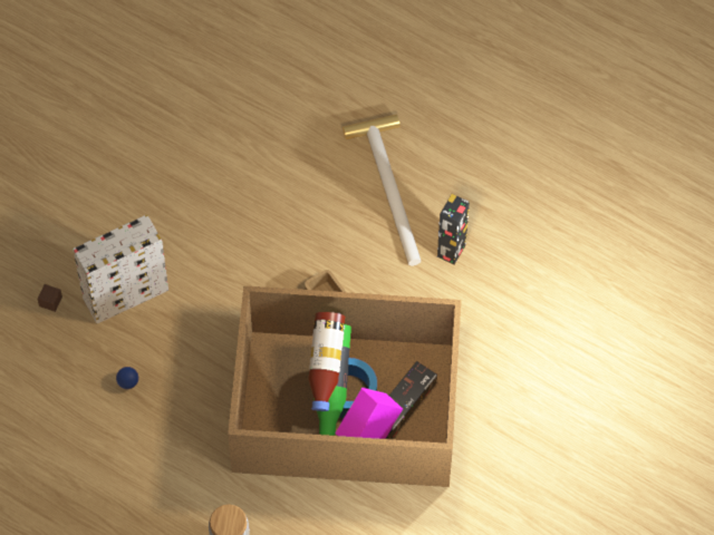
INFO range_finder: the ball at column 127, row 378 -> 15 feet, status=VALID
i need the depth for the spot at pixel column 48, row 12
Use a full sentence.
The depth at the spot at pixel column 48, row 12 is 16 feet.
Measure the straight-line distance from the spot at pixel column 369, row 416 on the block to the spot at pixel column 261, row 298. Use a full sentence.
The segment joining the spot at pixel column 369, row 416 on the block and the spot at pixel column 261, row 298 has a length of 1 foot.
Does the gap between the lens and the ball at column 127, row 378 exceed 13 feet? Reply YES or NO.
YES
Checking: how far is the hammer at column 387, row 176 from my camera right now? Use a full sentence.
The depth at the hammer at column 387, row 176 is 16 feet.
